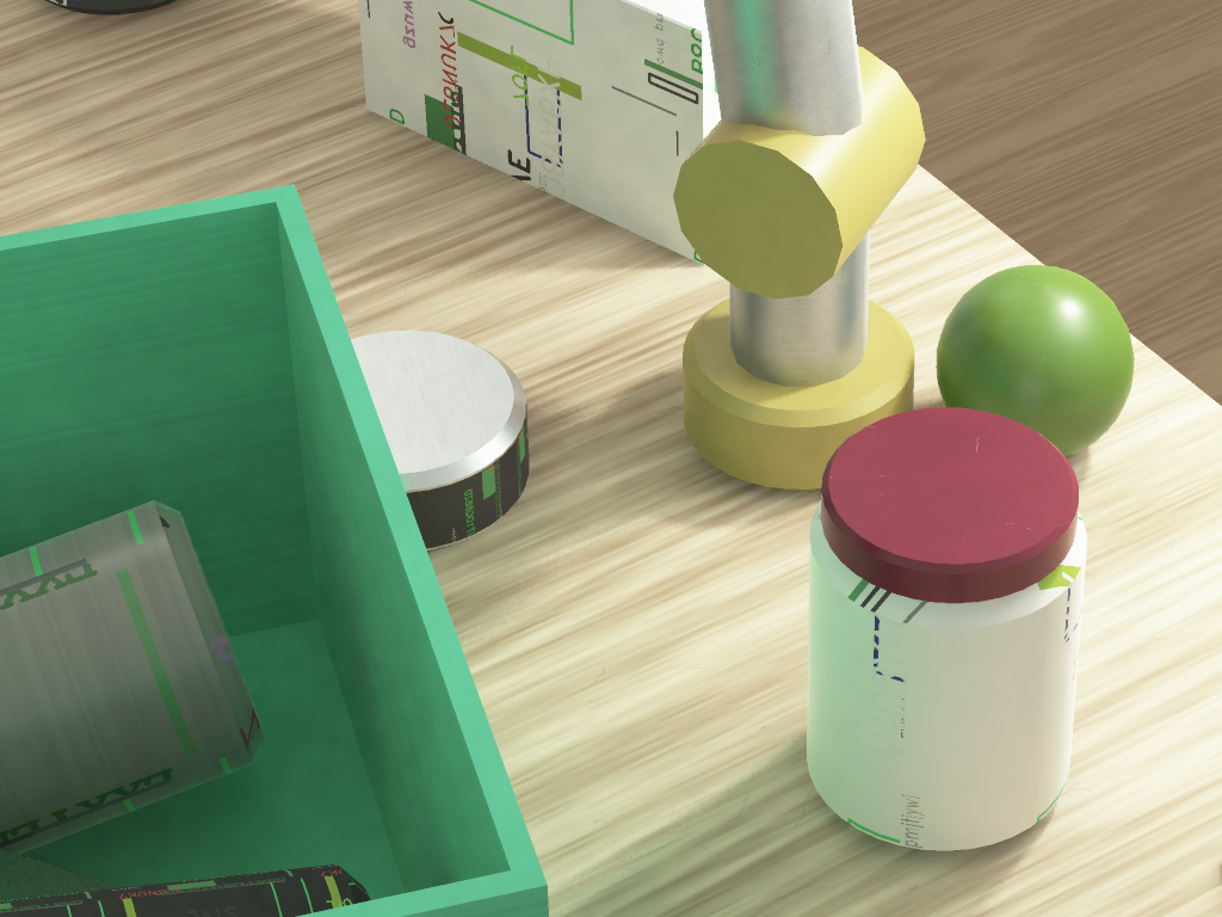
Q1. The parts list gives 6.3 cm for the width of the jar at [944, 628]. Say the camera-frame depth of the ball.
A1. roughly 95.1 cm

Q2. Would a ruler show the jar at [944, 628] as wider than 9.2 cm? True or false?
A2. false

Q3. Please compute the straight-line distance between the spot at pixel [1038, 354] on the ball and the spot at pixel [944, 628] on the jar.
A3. roughly 14.7 cm

